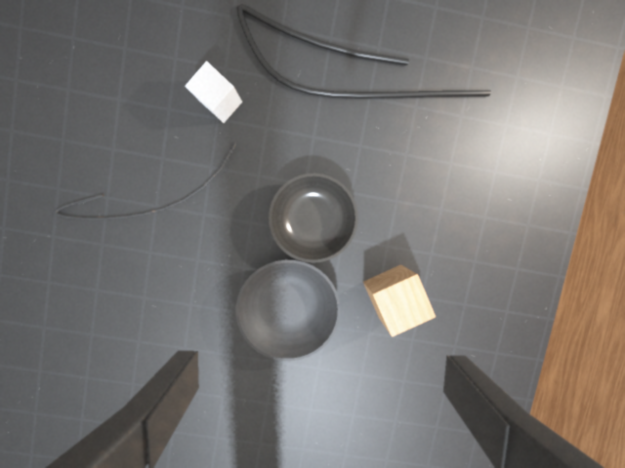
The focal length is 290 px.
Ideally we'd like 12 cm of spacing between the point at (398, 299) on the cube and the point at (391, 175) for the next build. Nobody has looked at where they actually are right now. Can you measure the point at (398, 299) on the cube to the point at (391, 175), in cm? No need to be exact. 14 cm
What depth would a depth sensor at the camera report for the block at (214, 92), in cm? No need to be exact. 28 cm
